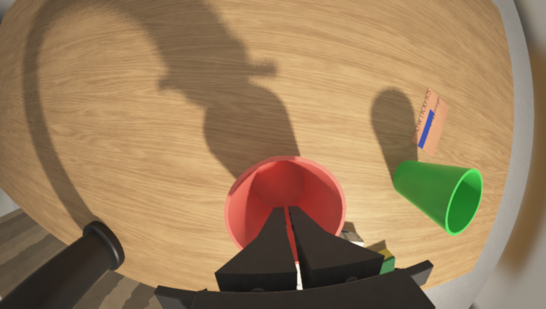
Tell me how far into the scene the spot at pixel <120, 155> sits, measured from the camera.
213 mm

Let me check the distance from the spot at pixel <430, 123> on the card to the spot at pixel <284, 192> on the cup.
228 mm

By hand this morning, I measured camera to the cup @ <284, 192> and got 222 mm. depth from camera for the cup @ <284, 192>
222 mm

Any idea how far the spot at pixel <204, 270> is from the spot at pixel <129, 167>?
176 mm

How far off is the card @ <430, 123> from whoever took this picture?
220 mm

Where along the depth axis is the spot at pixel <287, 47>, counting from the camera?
202 mm

